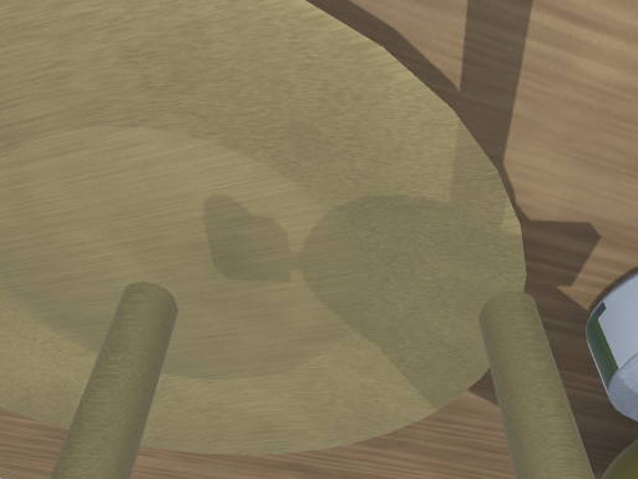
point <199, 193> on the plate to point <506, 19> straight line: 102 millimetres.
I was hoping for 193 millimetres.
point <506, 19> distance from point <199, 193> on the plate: 102 millimetres.
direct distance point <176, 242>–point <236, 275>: 26 millimetres.
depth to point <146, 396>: 104 millimetres.
